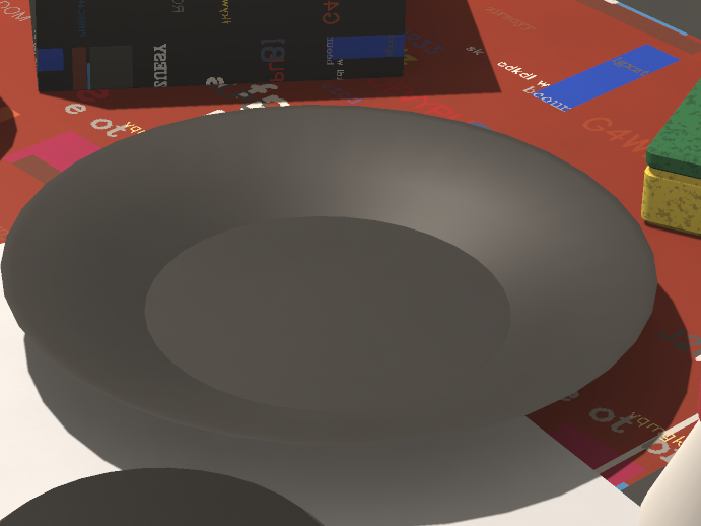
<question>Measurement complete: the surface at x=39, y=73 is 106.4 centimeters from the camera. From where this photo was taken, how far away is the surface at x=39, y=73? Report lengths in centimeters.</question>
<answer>106.4</answer>
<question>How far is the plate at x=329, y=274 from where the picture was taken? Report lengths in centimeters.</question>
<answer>95.6</answer>
